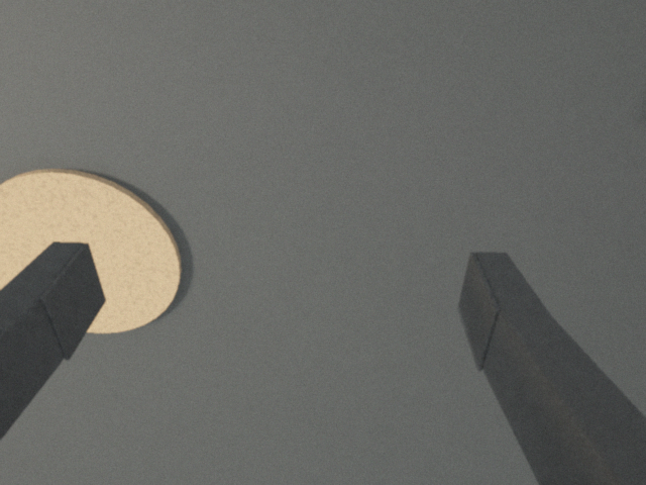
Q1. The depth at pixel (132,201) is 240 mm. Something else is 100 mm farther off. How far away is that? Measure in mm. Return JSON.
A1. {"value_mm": 340}

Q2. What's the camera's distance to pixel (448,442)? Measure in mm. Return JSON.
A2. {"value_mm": 368}

